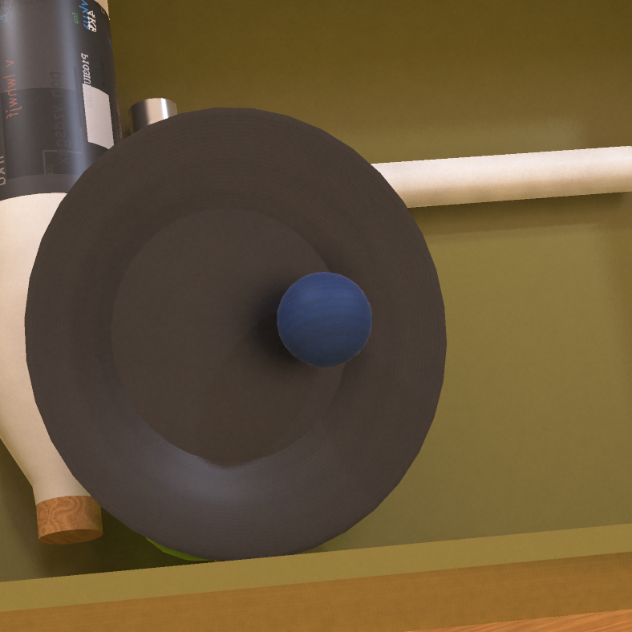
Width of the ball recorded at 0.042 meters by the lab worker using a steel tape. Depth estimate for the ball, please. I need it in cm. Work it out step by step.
True span ~ 4.2 cm (as stated)
Endpoints: (277, 319), (371, 319)
Apparent span = 371 - 277 = 94 px
Focal length ~ 1520 px
Distance from the camera = focal length * true span / apparent span = 1520 * 4.2 / 94 = 67.9 cm
